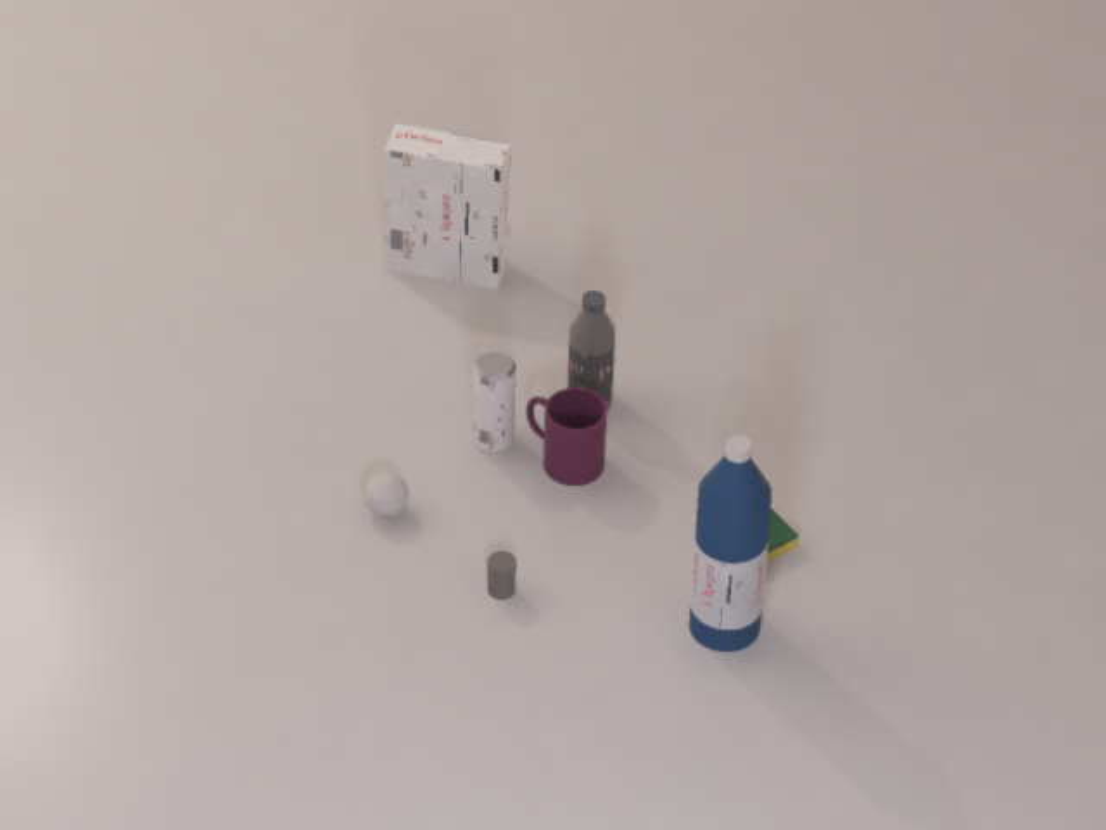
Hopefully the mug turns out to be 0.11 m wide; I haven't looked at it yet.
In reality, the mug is 0.08 m wide.
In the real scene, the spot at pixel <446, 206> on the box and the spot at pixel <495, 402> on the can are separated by 0.34 m, point to point.
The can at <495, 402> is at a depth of 5.34 m.
